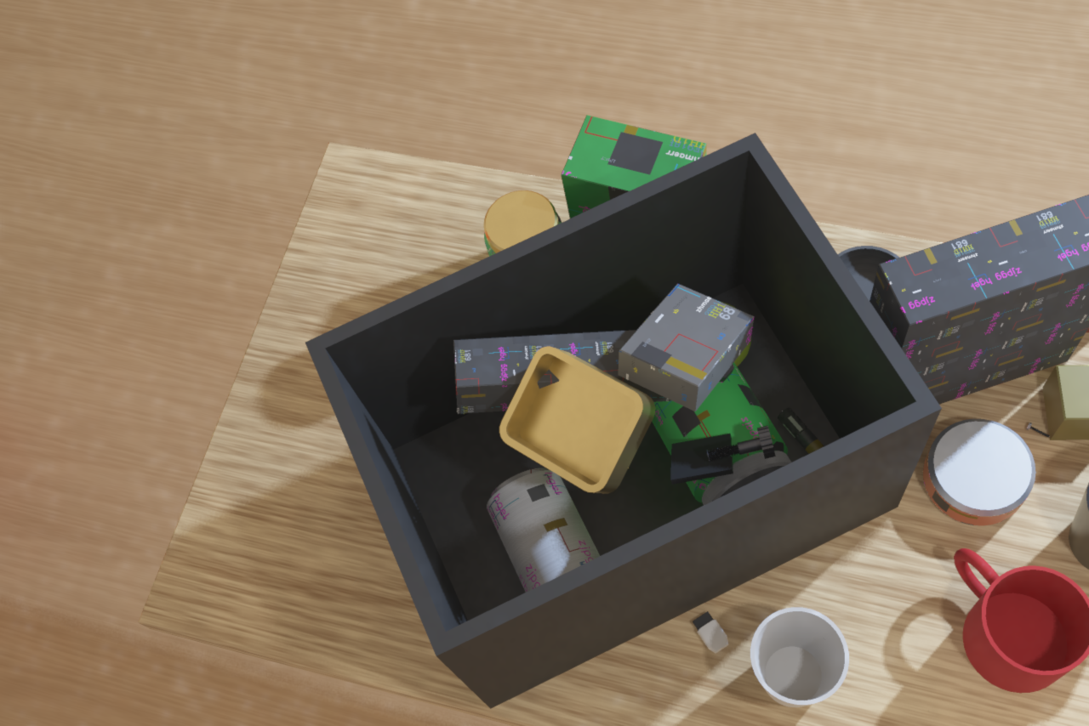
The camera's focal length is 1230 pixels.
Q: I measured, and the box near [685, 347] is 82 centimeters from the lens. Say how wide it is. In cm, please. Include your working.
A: Depth ≈ 82.0 cm (your figure)
Edges: (648, 316), (723, 375)
Span in the image = √((723 - 648)² + (375 - 316)²) = 95 px
Real span = depth · span in the image / focal length = 82.0 · 95 / 1230 = 6.3 cm
